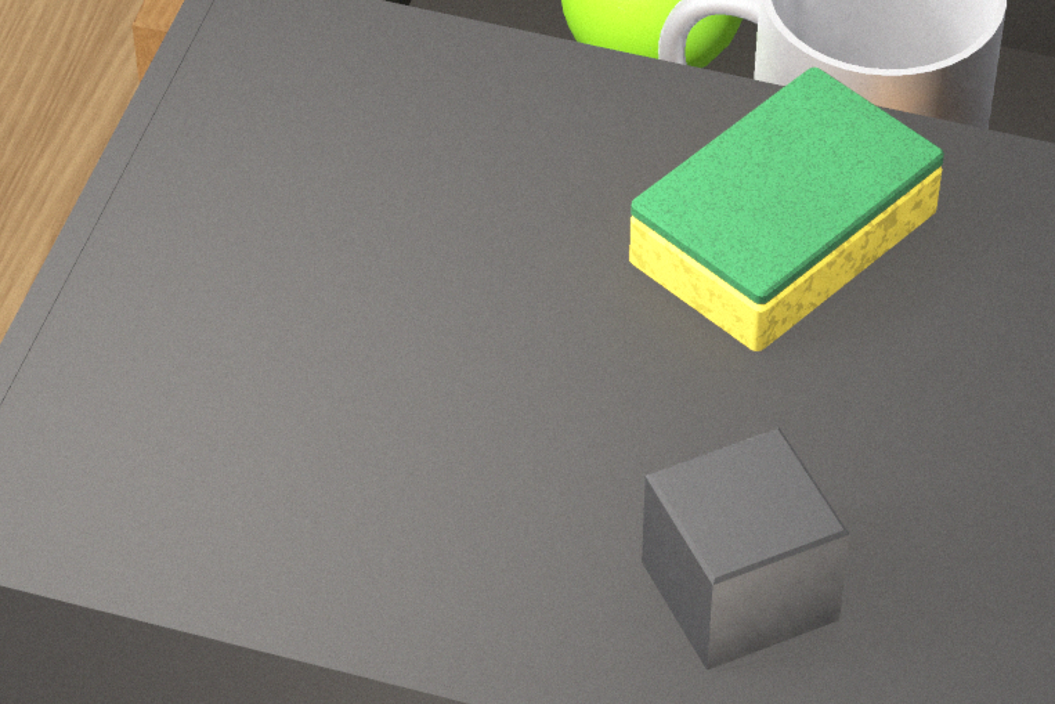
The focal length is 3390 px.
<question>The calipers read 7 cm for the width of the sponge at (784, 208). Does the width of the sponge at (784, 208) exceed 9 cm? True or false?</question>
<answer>false</answer>
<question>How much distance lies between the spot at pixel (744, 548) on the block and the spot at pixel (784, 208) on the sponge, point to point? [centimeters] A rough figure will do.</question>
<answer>17 cm</answer>
